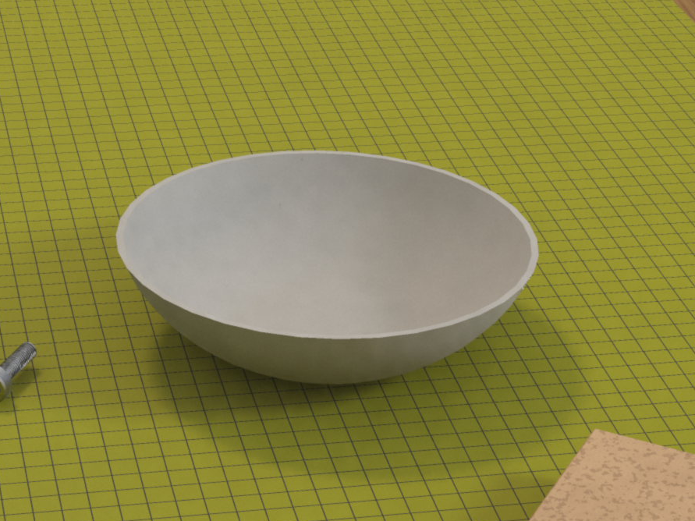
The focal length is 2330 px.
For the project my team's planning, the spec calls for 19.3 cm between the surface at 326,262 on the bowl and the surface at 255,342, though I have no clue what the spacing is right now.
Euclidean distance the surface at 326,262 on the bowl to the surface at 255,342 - 14.4 cm
